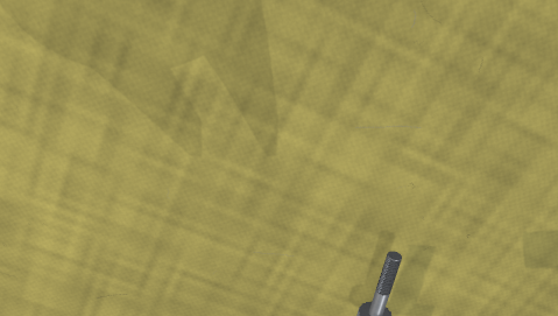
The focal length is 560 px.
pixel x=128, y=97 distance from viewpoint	16.1 centimetres
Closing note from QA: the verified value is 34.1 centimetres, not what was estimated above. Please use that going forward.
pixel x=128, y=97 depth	34.1 centimetres
